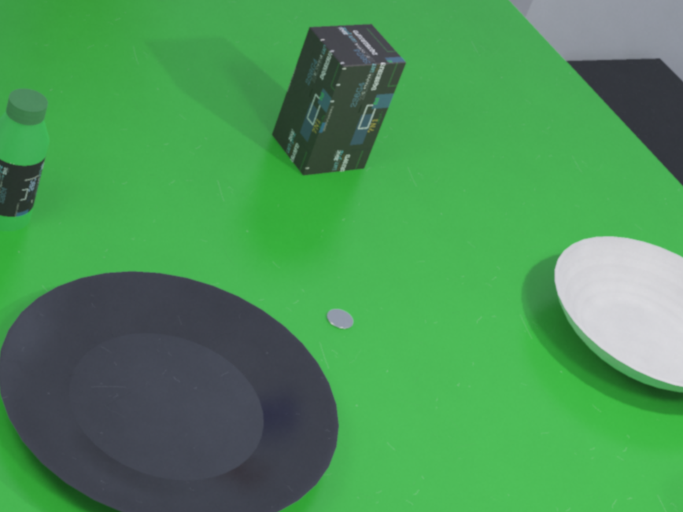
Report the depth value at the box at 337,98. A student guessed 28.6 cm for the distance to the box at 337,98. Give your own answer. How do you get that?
Physical size: about 14.4 cm
Edge pixels: (312, 174), (364, 25)
Size in the image = sqrt((364 - 312)^2 + (174 - 25)^2) = 158 px
Focal length: about 1540 px
Distance from the camera = focal length * physical size / size in the image = 1540 * 14.4 / 158 = 140.4 cm
